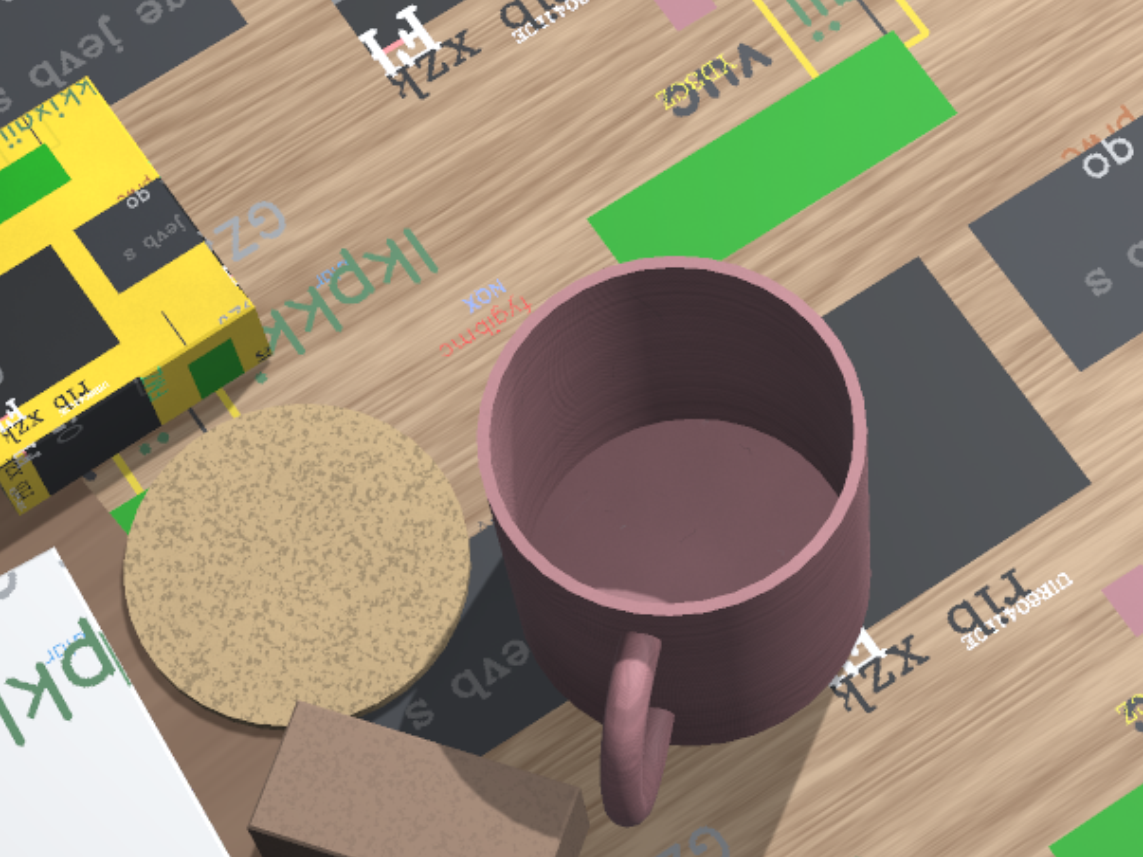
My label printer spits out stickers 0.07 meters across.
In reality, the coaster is 0.09 meters wide.
